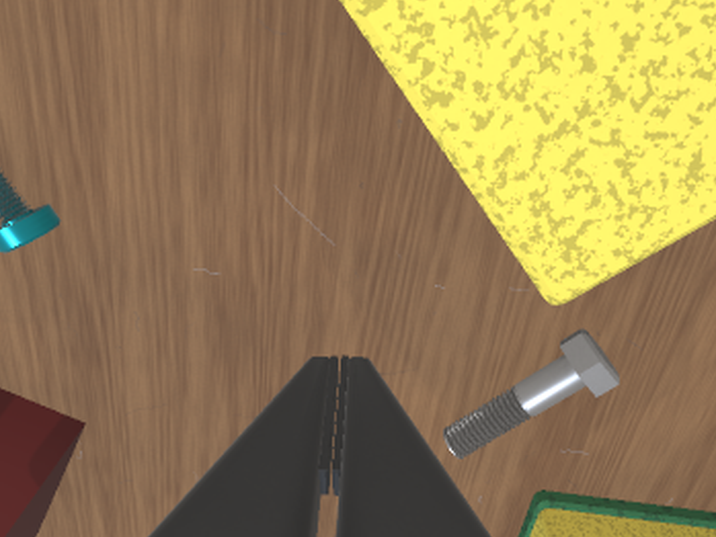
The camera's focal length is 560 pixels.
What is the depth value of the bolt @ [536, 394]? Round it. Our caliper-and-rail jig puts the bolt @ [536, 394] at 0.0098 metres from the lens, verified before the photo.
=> I think there's been a mix-up: it looks like 0.15 metres, not 0.0098 metres.
